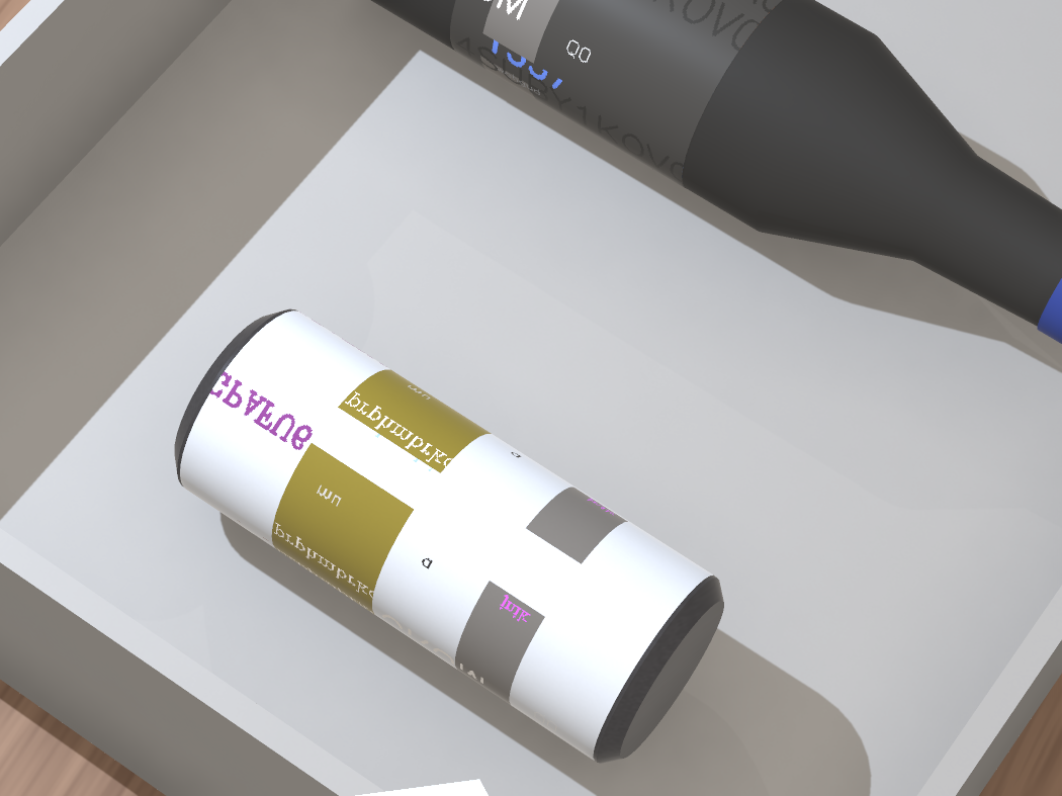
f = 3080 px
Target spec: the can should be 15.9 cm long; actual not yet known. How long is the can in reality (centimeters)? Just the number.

13.8

